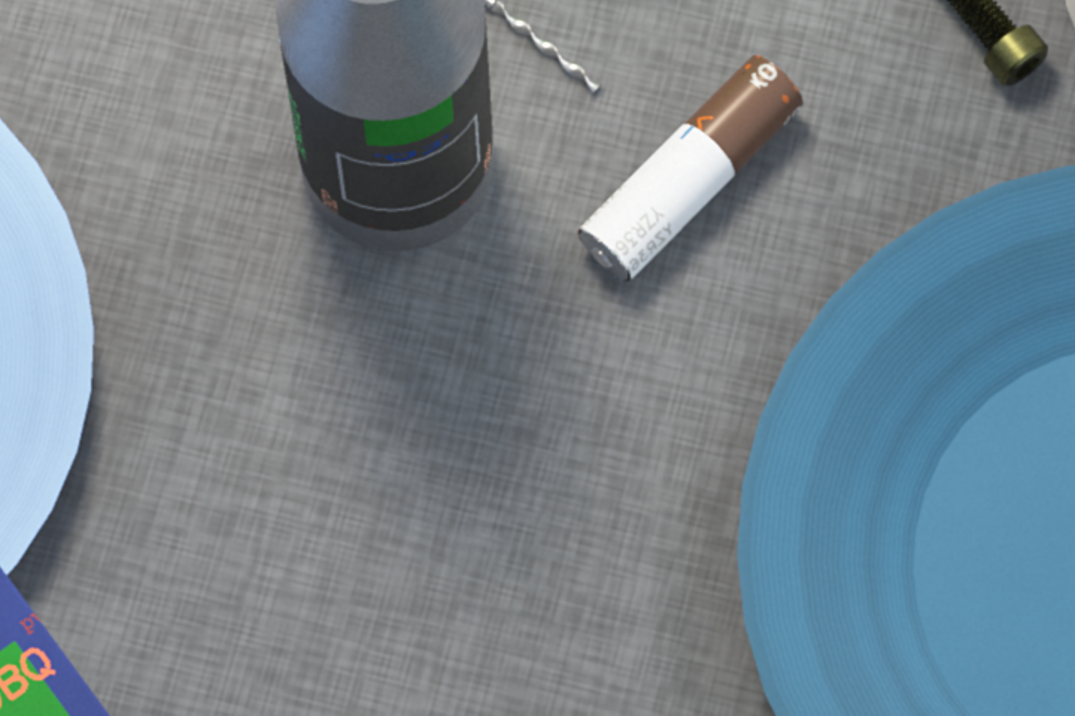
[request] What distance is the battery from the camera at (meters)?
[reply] 1.23
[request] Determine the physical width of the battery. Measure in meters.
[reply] 0.02
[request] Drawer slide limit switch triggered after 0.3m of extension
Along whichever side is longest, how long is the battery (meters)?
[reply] 0.07
